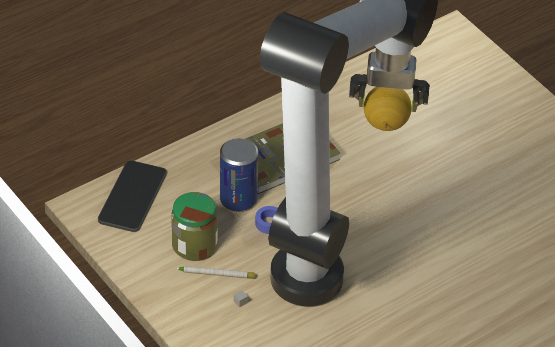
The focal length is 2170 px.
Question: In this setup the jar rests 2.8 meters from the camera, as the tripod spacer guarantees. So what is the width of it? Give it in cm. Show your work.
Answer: Distance = 280.0 cm, as given
Edge pixels: (171, 225), (217, 225)
Size in the image = 217 - 171 = 46 px
Physical size = distance * size in the image / focal length = 280.0 * 46 / 2170 = 5.9 cm
